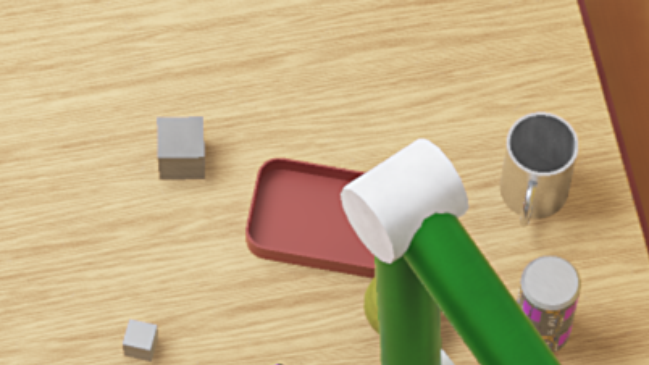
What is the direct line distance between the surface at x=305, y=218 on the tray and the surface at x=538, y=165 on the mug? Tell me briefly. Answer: About 0.28 m, straight-line.
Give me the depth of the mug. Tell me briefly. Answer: The mug sits about 3.17 m away.
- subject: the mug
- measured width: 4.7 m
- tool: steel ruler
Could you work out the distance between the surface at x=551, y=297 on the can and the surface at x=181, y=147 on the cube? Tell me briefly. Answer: My estimate is 0.46 m.
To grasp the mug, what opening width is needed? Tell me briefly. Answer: I think there's been a mix-up: it looks like 0.08 m, not 4.7 m.
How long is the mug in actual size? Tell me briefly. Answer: Around 0.12 m long.
